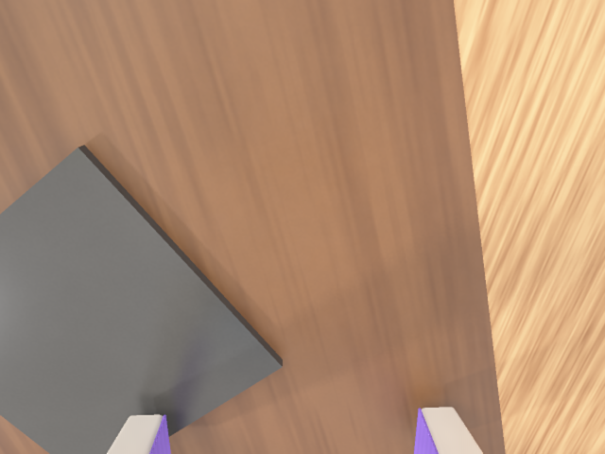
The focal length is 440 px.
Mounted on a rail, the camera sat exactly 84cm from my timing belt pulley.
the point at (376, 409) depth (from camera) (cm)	12.9
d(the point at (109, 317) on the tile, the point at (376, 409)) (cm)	8
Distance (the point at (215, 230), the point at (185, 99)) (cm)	3.1
